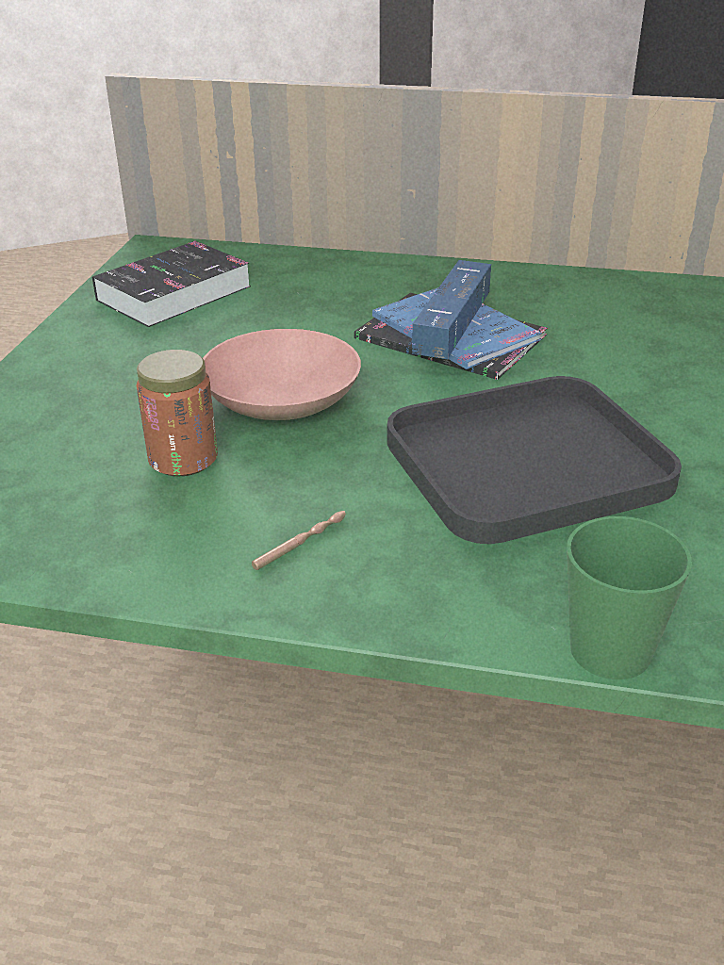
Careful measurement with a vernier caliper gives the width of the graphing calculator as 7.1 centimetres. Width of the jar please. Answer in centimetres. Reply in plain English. Somewhere near 6.9 cm.
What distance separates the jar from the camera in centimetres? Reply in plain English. Somewhere near 97.1 cm.
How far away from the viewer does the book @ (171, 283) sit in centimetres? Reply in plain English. It's roughly 133 cm from the lens.
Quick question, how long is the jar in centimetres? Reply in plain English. I'd put the jar at 12.6 cm.
